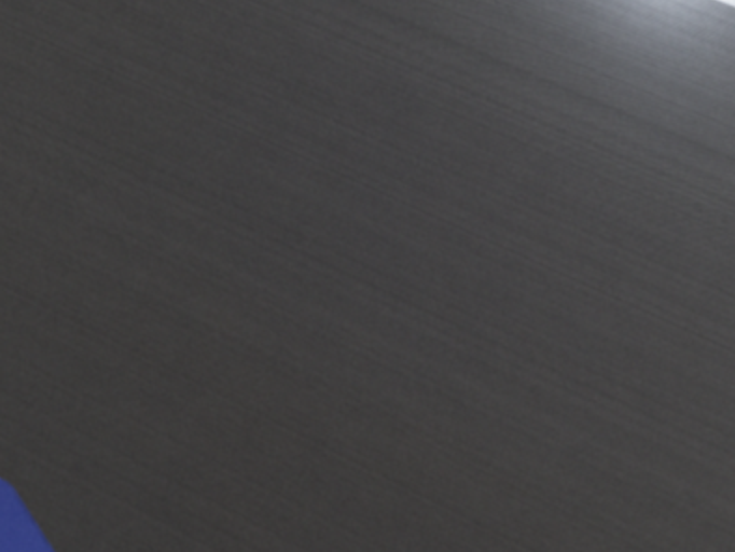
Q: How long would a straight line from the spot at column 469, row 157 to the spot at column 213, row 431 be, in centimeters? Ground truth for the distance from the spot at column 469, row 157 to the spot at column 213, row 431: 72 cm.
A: Straight line: 72 cm.
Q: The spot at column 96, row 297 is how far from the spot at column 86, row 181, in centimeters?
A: I get 18 cm.
